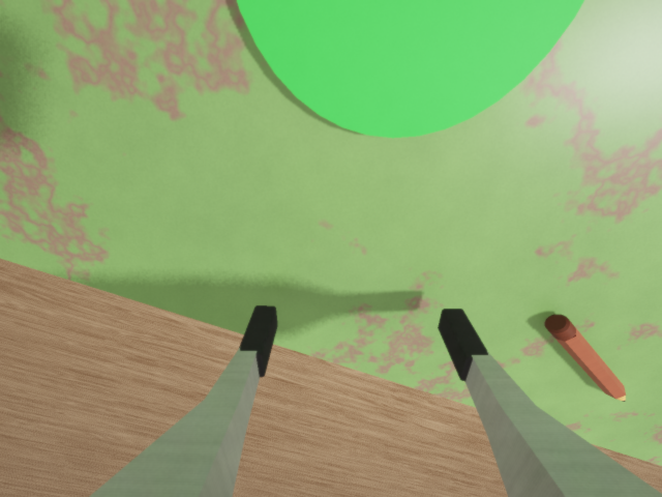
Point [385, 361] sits 156 millimeters from the camera.
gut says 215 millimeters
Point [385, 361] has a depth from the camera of 156 millimeters.
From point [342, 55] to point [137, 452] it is 2614 millimeters.
